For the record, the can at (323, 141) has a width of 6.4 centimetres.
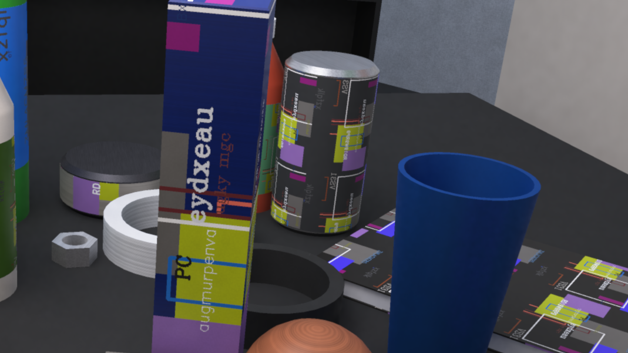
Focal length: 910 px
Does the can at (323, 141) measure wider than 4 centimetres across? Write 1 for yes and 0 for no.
1
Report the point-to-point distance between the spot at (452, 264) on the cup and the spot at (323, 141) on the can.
20.4 centimetres
